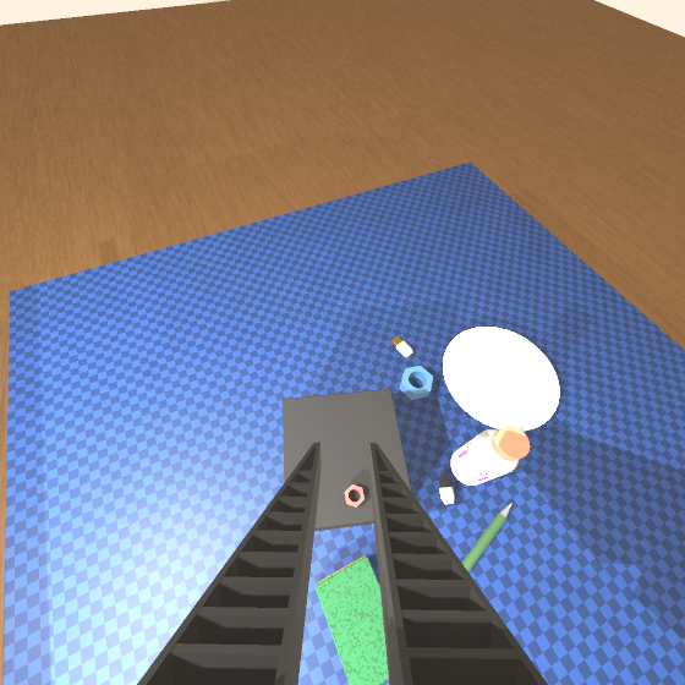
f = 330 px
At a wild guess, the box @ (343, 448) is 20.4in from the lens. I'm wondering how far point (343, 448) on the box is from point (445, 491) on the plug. approximately 6in
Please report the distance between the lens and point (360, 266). approximately 22.7in
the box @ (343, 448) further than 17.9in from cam no
